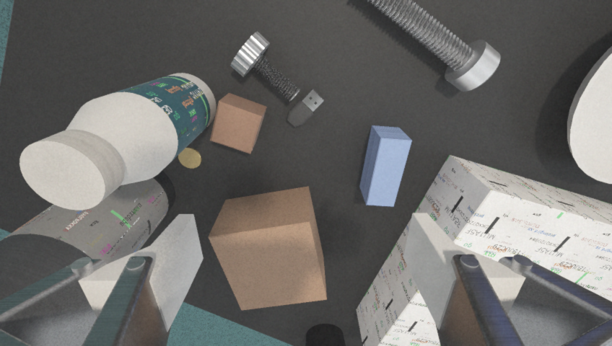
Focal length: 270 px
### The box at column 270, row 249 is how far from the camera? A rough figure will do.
21 cm

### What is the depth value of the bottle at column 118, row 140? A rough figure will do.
12 cm

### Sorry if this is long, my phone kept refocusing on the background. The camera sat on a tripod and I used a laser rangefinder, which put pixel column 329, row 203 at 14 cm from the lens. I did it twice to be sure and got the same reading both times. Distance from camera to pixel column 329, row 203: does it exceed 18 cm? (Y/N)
N

